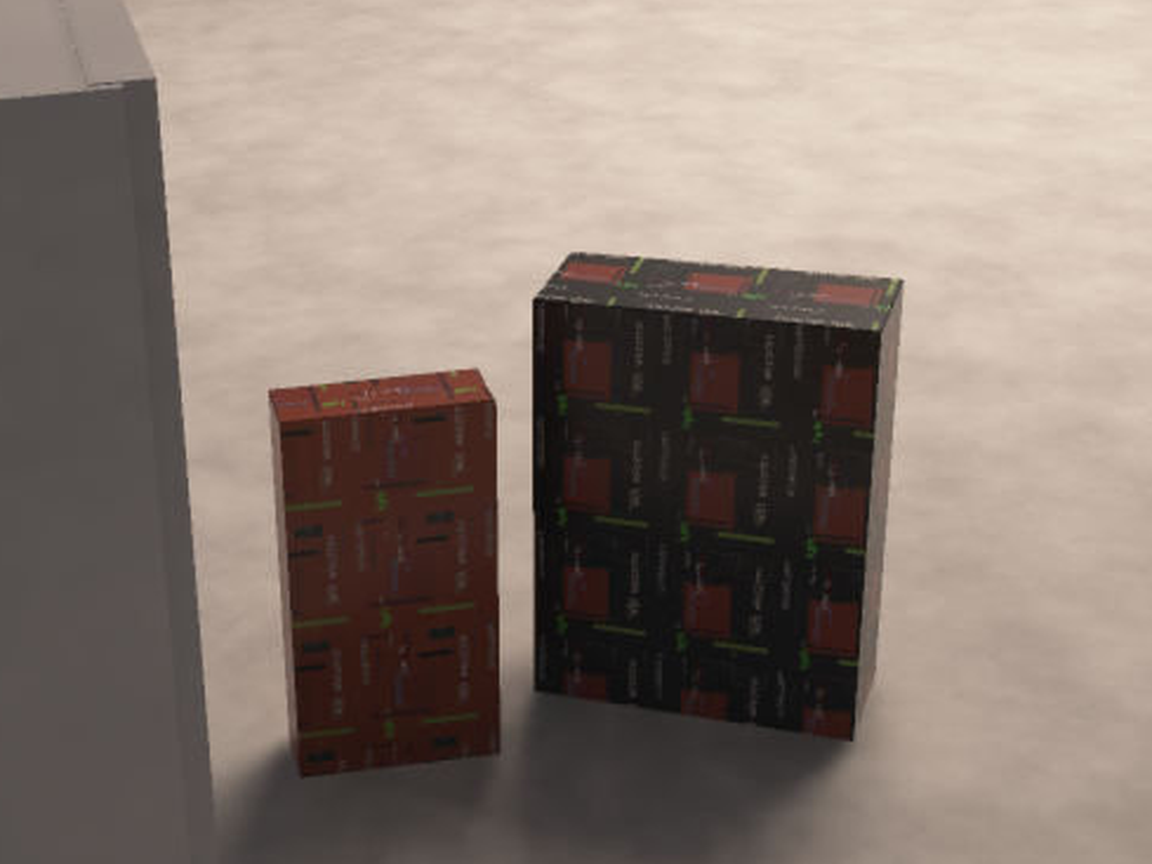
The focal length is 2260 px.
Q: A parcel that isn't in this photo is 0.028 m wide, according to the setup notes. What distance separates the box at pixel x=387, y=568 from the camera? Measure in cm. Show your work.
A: Actual size ≈ 10.0 cm
Edges: (281, 579), (498, 565)
Size in the image = √((498 - 281)² + (579 - 565)²) = 217 px
Distance = focal length · actual size / size in the image = 2260 · 10.0 / 217 = 104.1 cm
